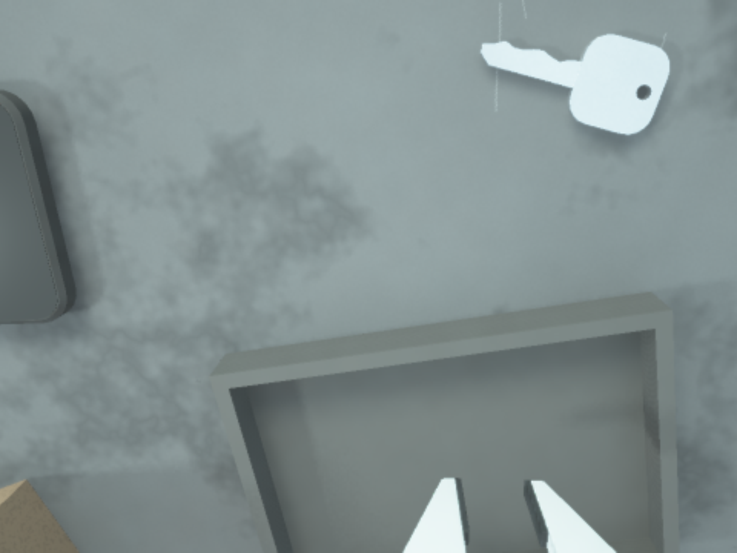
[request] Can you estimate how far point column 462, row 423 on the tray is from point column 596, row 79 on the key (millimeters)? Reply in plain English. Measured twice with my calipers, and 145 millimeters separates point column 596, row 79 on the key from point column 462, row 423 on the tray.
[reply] The stated value is 145 millimeters.
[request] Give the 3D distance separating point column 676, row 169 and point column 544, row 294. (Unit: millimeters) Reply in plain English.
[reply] Straight line: 67 millimeters.
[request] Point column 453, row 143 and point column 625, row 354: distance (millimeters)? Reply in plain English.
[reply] Straight line: 110 millimeters.
